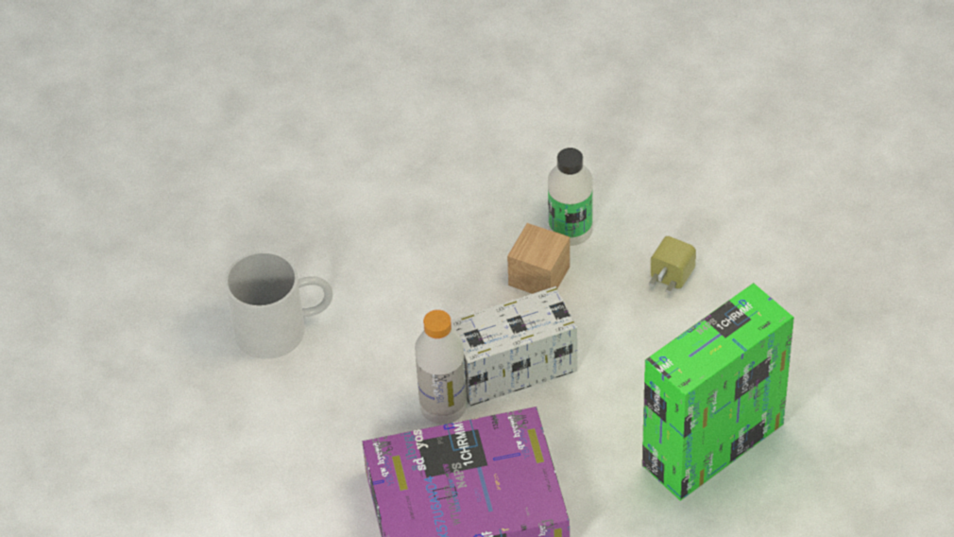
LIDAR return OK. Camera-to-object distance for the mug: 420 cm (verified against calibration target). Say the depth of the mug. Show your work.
Depth = 420.0 cm (as stated)
Answer: 420.0 cm
